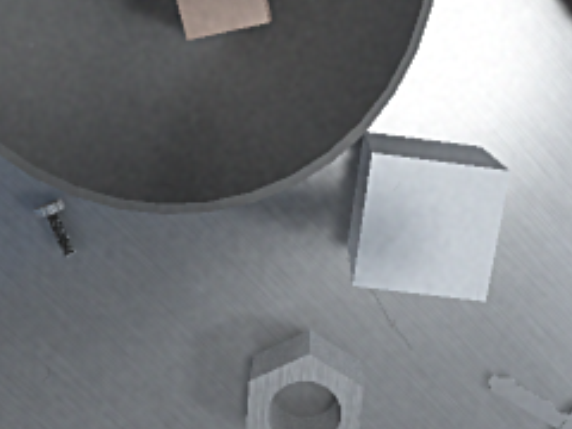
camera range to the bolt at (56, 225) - 27.4 centimeters.
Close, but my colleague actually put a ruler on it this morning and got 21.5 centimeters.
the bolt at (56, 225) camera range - 21.5 centimeters.
